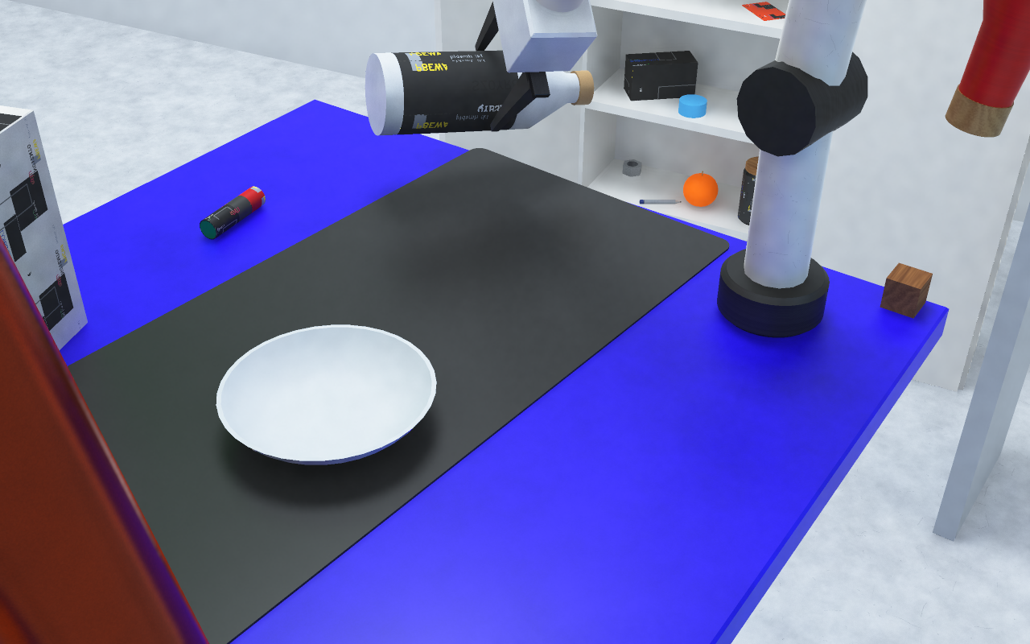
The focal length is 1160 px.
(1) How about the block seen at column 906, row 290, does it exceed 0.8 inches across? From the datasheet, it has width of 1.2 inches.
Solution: yep
